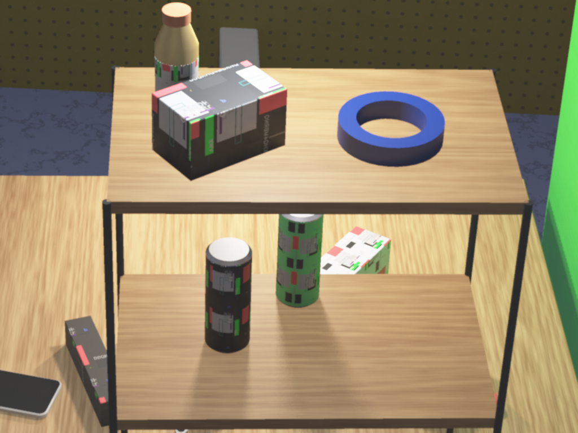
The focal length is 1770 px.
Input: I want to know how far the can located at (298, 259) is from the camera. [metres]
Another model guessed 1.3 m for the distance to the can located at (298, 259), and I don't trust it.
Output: 2.1
